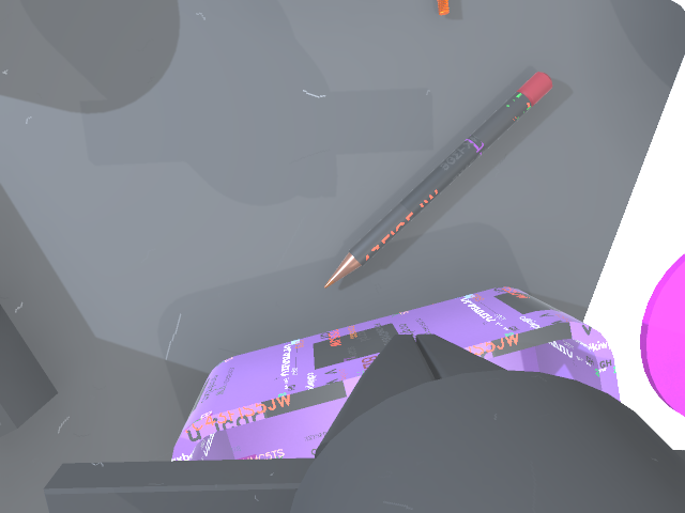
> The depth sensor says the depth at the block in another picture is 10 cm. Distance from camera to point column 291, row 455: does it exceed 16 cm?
yep
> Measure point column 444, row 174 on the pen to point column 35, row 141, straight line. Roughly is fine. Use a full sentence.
Going straight from point column 444, row 174 on the pen to point column 35, row 141 covers 15 cm.
